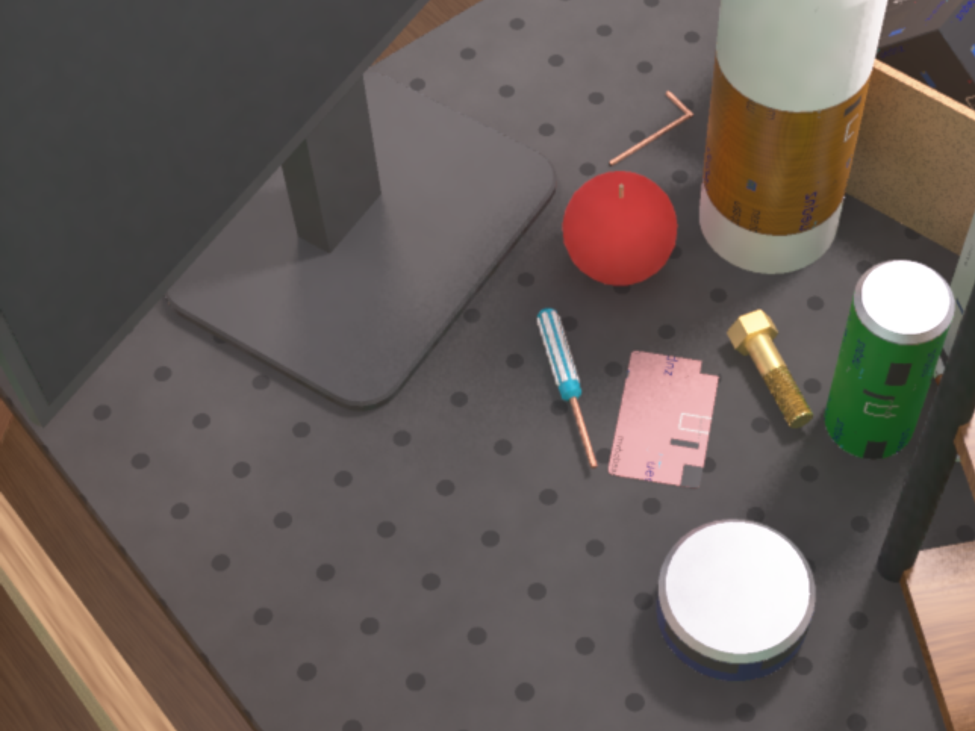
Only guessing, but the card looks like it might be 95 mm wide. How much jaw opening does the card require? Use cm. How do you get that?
Distance ≈ 102.8 cm
Edges: (619, 411), (709, 426)
Apparent span = √((709 − 619)² + (426 − 411)²) = 91 px
Focal length ≈ 1740 px
Actual span = distance × apparent span / focal length = 102.8 × 91 / 1740 = 5.4 cm
